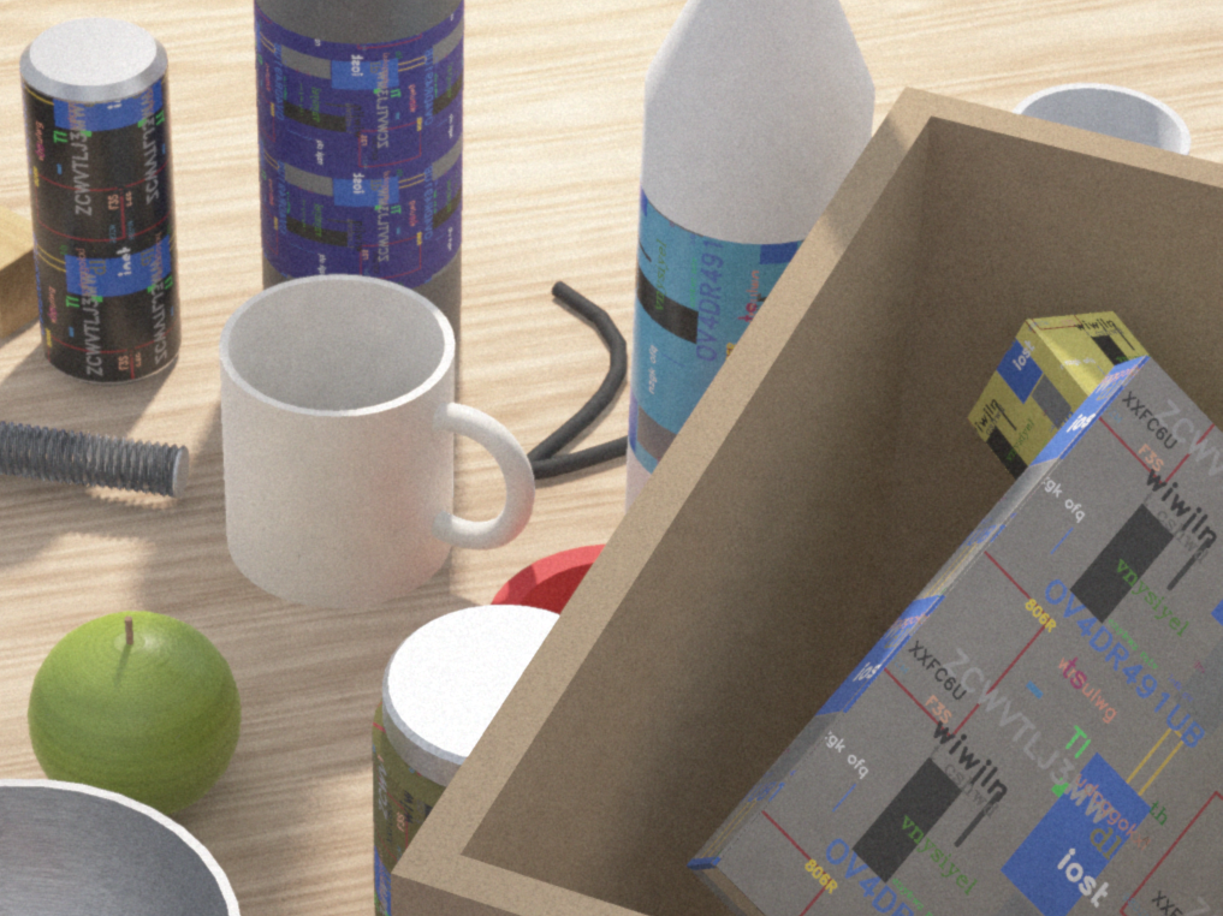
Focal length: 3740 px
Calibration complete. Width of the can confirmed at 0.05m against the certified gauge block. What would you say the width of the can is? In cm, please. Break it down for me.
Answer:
Physical size ≈ 5.0 cm, as given
No estimate is needed, so the answer is 5.0 cm.
